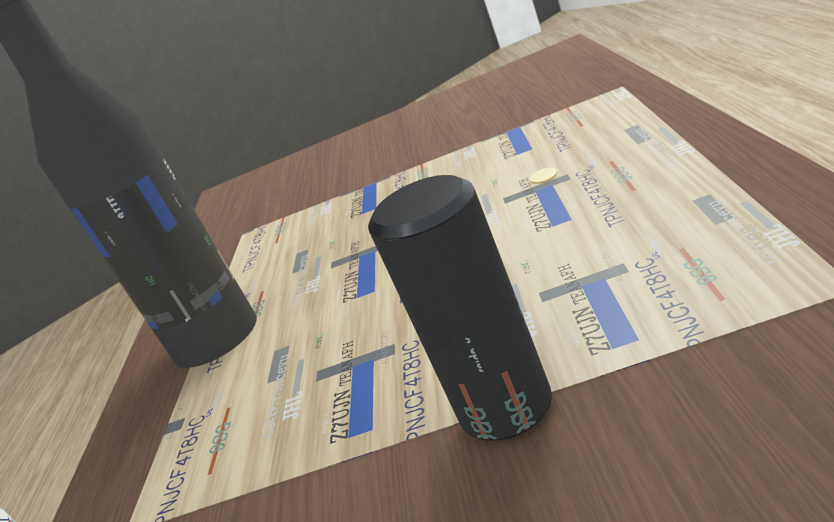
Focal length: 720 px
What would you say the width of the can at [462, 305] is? It measures about 2 inches.
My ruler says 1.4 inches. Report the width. It's 1.4 inches, as stated.
